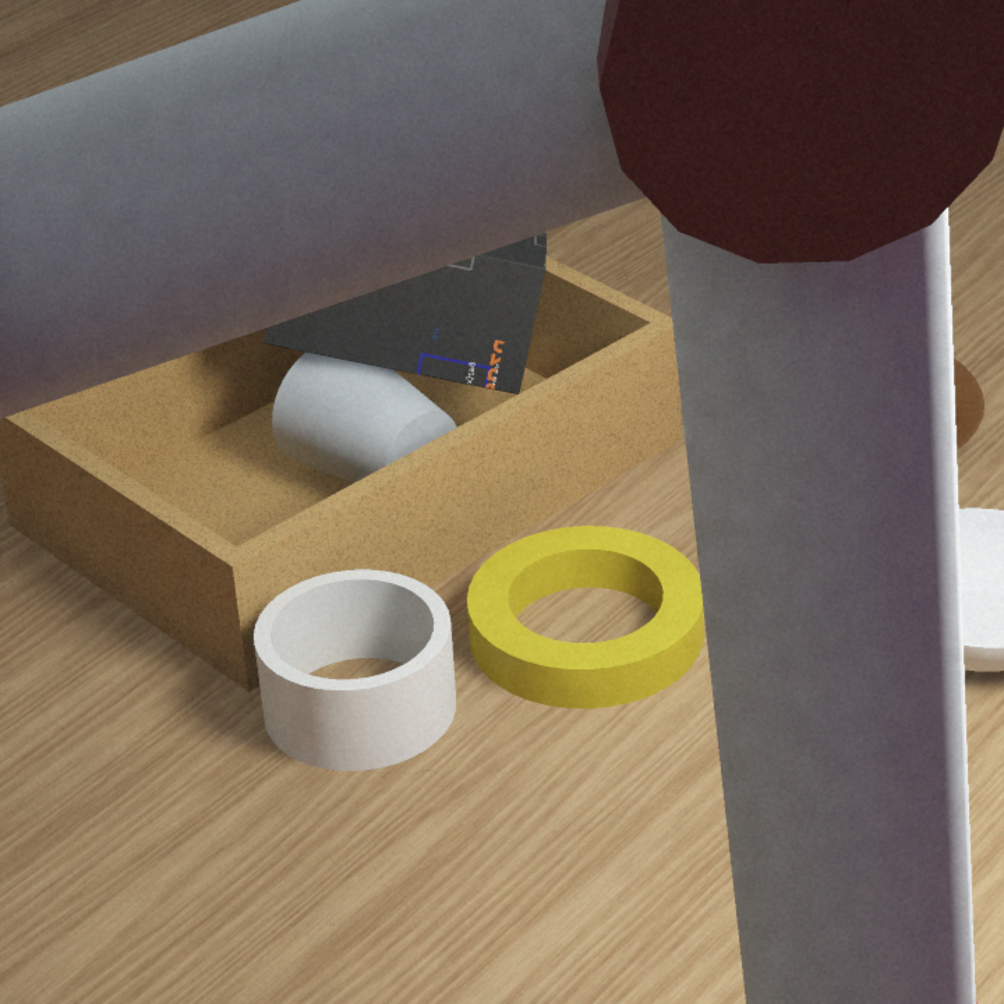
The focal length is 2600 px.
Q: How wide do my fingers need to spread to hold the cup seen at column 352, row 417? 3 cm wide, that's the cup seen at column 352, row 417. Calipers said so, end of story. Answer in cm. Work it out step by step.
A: Physical size = 3.0 cm, as given
There's nothing to calculate: the width is 3.0 cm.
